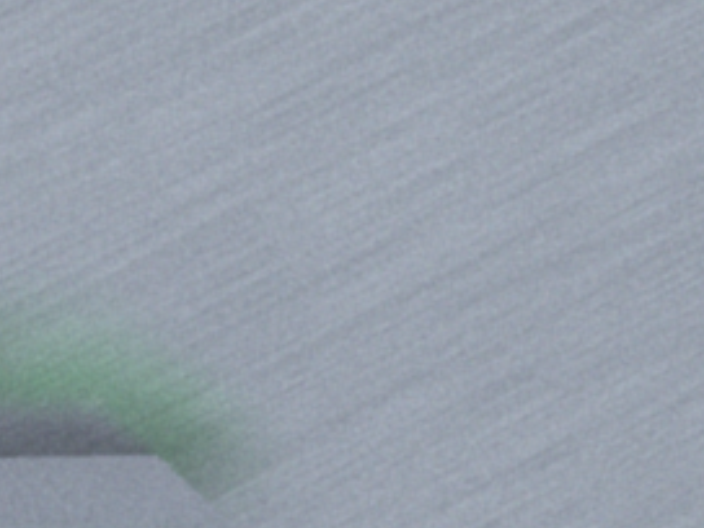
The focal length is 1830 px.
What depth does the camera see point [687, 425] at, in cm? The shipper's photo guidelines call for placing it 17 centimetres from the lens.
~15 cm.
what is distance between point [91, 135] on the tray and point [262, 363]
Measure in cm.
~2.1 cm.
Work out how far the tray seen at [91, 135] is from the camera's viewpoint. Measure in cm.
~12.9 cm.
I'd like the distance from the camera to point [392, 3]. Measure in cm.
~13.6 cm.
